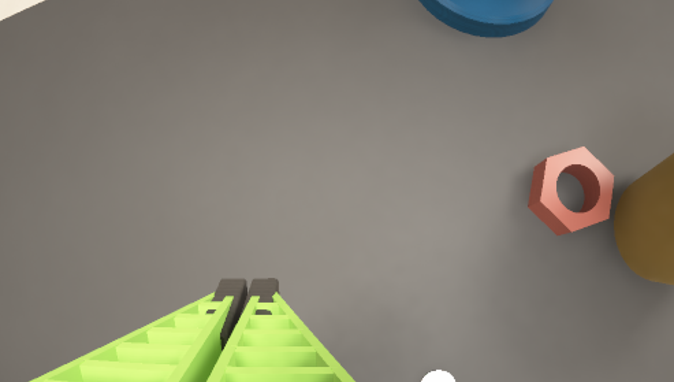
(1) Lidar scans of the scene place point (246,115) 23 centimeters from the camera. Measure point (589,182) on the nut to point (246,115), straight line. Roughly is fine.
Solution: It comes to 15 centimeters.
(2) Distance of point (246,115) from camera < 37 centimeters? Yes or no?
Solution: Yes
